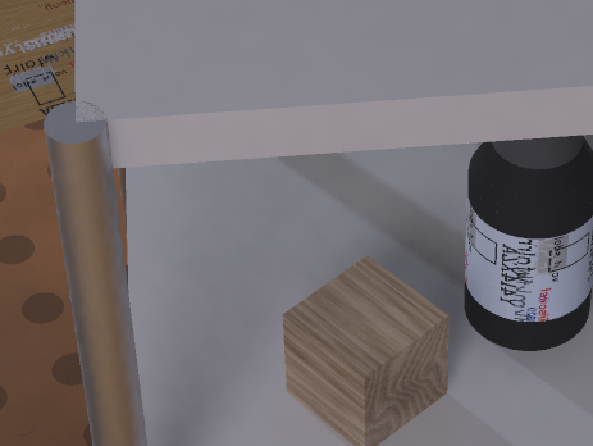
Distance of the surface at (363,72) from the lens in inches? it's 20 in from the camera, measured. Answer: 20 in.
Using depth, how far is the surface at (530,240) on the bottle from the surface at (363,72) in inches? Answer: About 5.3 in.
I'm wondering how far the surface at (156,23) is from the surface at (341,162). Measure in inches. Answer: About 8 in.
